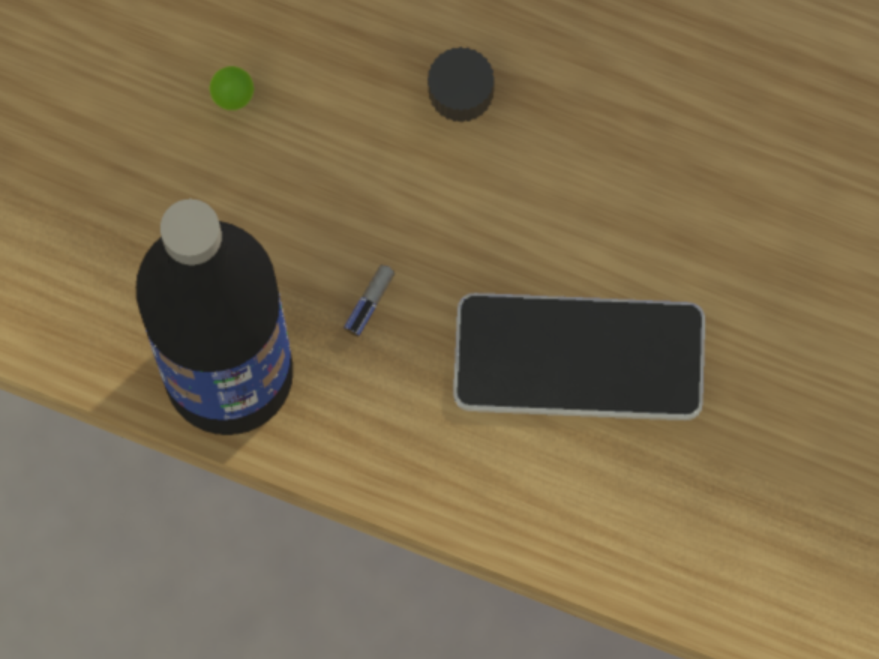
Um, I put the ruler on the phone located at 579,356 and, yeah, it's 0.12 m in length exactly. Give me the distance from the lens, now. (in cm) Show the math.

Physical size ~ 12.0 cm (your figure)
Opposite edges: (456, 351), (702, 362)
Apparent size = sqrt((702 - 456)**2 + (362 - 351)**2) = 246 px
Focal length ~ 3790 px
Distance = focal length * physical size / apparent size = 3790 * 12.0 / 246 = 184.9 cm
